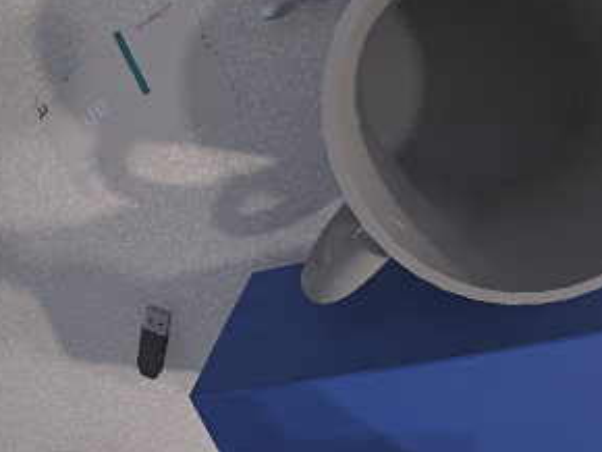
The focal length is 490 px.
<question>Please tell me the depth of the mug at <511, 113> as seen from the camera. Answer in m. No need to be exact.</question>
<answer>Around 0.17 meters.</answer>
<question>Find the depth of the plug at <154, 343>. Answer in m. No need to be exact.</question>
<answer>Around 0.23 meters.</answer>
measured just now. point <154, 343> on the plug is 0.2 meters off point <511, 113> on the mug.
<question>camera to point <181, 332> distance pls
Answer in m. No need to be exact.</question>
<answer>Around 0.25 meters.</answer>
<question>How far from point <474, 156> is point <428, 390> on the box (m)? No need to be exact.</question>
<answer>Around 0.1 meters.</answer>
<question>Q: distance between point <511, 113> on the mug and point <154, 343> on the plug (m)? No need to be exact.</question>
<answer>0.2 meters.</answer>
